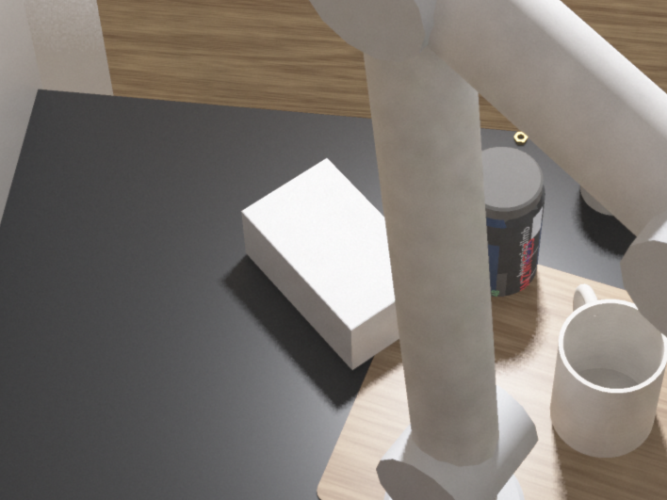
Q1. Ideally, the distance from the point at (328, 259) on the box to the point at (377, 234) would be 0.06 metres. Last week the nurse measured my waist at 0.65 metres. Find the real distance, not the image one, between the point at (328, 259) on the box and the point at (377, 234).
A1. ~0.04 metres

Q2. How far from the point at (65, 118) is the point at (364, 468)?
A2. ~0.43 metres

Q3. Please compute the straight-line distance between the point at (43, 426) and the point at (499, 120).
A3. ~0.73 metres

